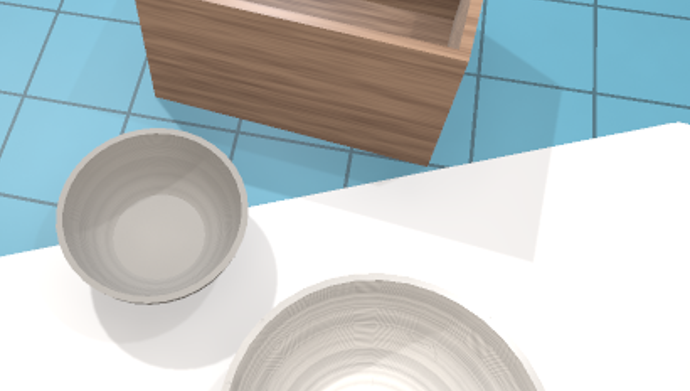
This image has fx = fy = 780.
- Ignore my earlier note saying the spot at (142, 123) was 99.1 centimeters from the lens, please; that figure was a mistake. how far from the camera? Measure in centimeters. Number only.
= 39.7
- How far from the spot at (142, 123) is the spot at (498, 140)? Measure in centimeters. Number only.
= 18.3
